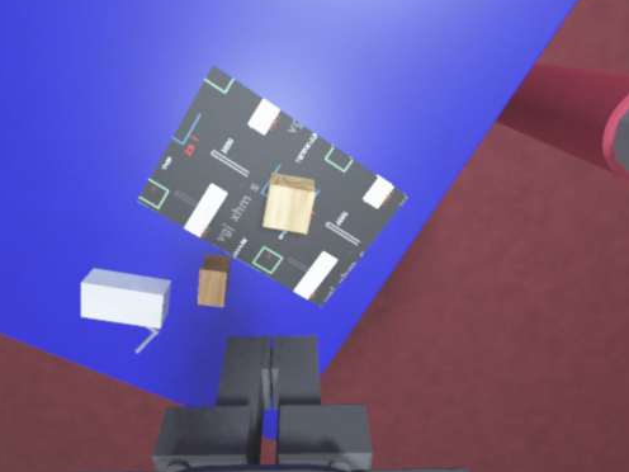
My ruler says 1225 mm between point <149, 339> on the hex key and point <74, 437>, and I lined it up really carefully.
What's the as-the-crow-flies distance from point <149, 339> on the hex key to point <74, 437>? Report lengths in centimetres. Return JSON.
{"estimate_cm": 122.5}

